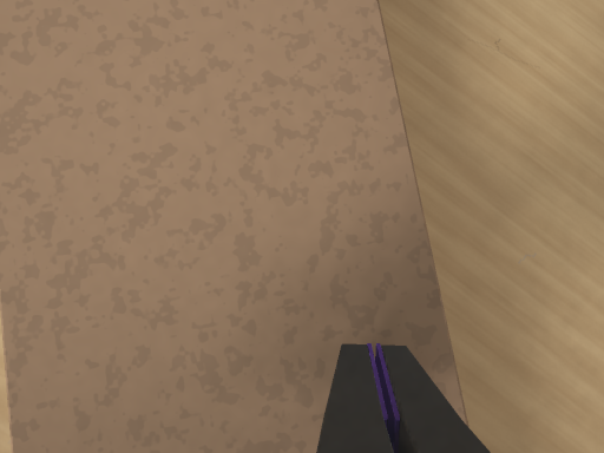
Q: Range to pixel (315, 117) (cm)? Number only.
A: 8.9
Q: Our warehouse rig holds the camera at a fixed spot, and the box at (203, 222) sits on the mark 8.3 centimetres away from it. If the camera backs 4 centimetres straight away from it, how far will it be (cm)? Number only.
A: 12.3
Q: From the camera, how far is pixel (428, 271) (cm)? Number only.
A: 8.7
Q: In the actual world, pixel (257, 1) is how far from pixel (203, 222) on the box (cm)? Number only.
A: 5.3
